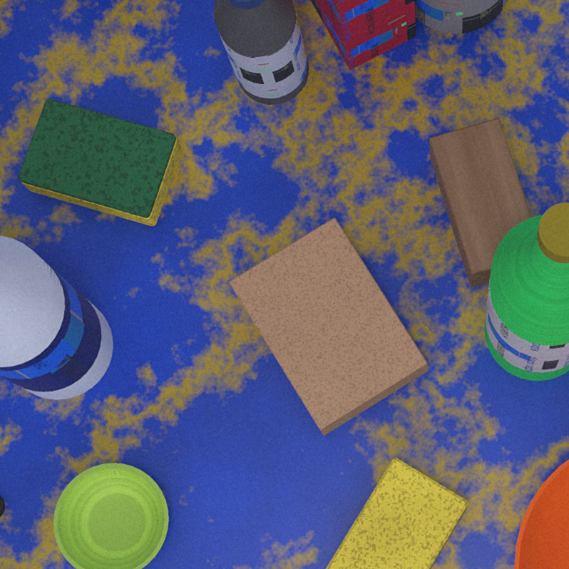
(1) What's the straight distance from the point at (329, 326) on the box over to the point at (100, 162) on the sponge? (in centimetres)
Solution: 20.5
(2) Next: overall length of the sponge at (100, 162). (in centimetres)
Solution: 10.3
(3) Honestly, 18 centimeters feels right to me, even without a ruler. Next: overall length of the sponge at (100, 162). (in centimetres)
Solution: 10.3
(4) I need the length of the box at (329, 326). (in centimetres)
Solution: 12.7
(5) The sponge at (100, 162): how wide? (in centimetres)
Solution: 6.8
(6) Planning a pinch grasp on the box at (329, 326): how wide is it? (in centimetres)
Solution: 8.7
